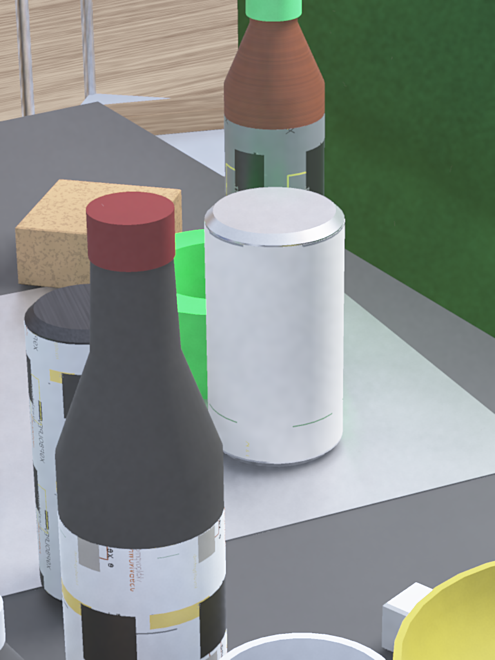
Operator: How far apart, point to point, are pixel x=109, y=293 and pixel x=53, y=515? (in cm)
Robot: 20.2 centimeters
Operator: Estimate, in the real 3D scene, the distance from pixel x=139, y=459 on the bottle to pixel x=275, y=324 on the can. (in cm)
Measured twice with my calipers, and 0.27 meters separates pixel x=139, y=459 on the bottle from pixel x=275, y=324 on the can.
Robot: 27 centimeters
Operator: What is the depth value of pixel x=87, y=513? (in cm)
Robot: 74.2 centimeters
